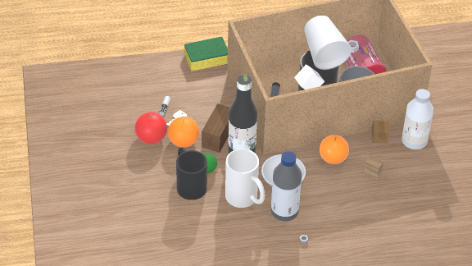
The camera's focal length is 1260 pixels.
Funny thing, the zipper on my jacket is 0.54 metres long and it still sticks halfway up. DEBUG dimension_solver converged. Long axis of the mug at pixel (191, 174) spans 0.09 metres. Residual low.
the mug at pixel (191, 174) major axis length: 0.09 metres
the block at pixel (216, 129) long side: 0.09 metres
